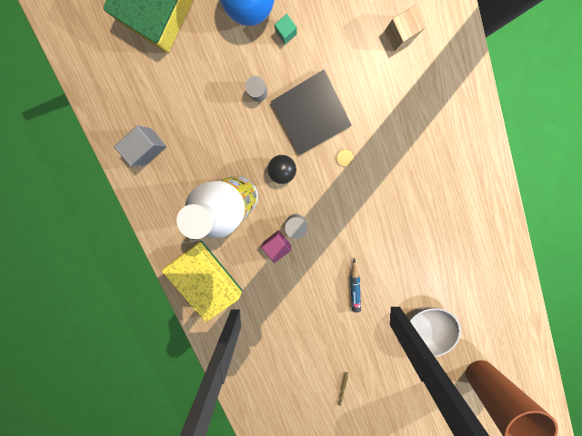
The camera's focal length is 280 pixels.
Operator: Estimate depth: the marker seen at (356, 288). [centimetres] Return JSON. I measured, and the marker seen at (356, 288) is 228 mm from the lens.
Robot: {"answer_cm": 22.8}
